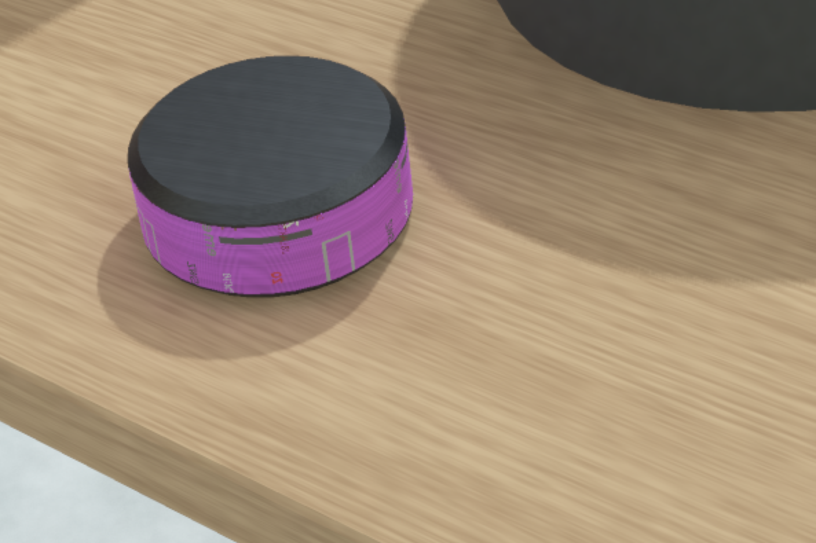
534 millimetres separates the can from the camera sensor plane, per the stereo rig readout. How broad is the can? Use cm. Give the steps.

Depth ≈ 53.4 cm (your figure)
Opposite edges: (135, 196), (407, 157)
Size in the image = √((407 - 135)² + (196 - 157)²) = 275 px
Focal length ≈ 2000 px
Actual size = depth × size in the image / focal length = 53.4 × 275 / 2000 = 7.3 cm
